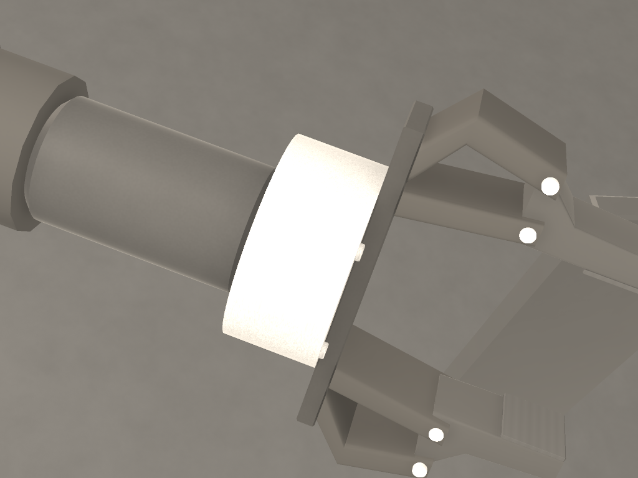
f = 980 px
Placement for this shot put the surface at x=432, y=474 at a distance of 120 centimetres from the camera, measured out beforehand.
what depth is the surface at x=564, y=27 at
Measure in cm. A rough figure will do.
175 centimetres.
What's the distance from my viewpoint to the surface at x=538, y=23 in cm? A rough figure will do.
173 centimetres.
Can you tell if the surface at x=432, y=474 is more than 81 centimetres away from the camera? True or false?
True.
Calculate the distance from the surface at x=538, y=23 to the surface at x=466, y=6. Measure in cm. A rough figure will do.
14 centimetres.
